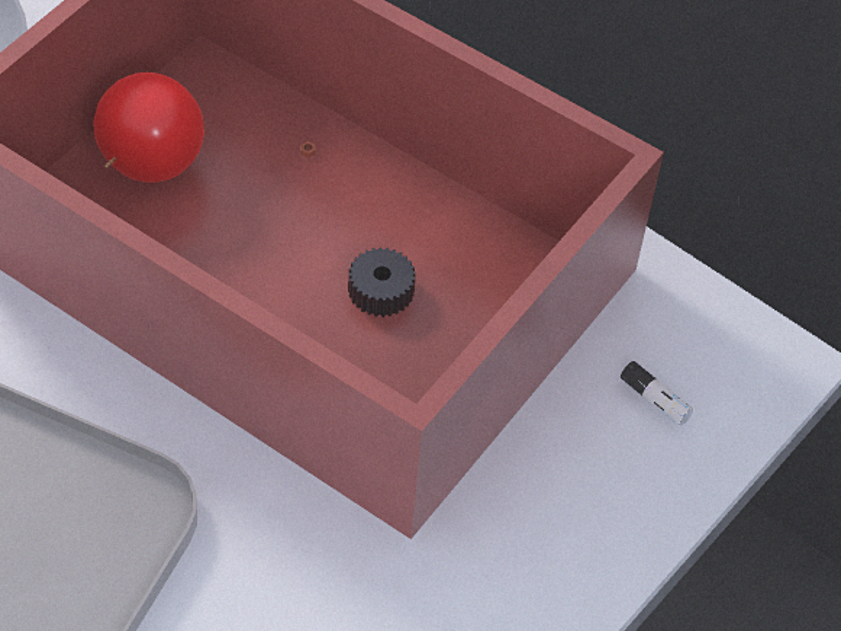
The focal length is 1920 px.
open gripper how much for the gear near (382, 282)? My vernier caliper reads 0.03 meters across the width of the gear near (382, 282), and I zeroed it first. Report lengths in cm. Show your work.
Actual span ≈ 3.0 cm (from the question)
There's nothing to calculate: the width is 3.0 cm.
